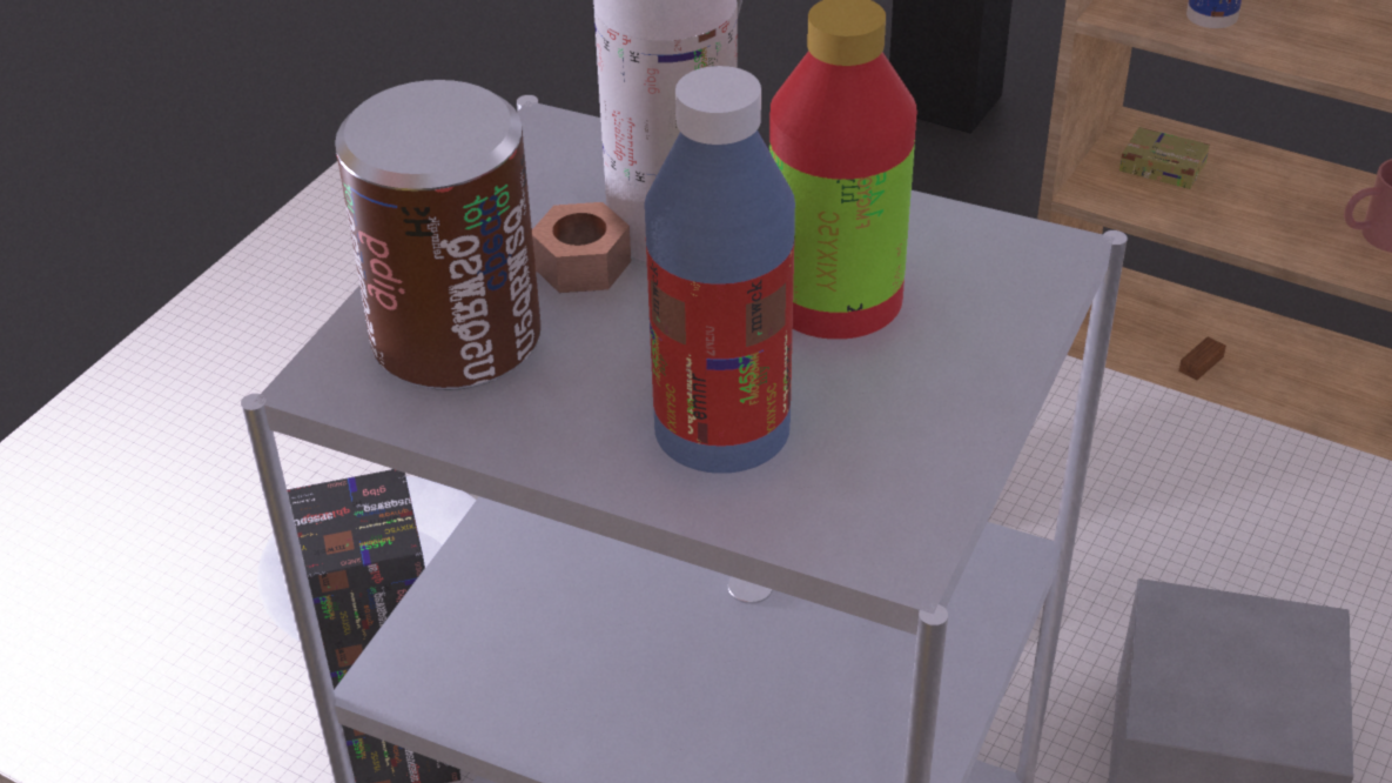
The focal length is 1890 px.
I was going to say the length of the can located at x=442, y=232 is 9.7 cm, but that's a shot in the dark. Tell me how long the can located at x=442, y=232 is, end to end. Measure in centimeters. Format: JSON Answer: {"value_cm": 12.6}
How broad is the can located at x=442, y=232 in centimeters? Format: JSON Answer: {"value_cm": 7.2}
